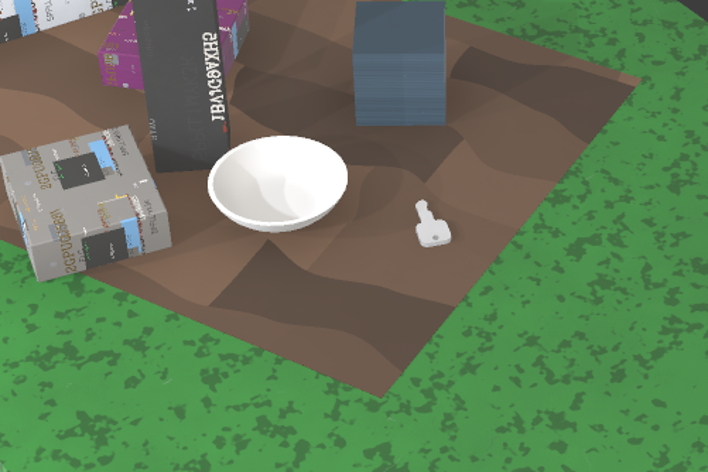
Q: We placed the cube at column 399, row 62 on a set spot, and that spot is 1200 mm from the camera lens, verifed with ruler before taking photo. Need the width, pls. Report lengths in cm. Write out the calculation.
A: Depth = 120.0 cm (as stated)
Edge pixels: (354, 63), (445, 63)
Size in the image = 445 - 354 = 91 px
Focal length ~ 1890 px
Physical size = depth * size in the image / focal length = 120.0 * 91 / 1890 = 5.8 cm
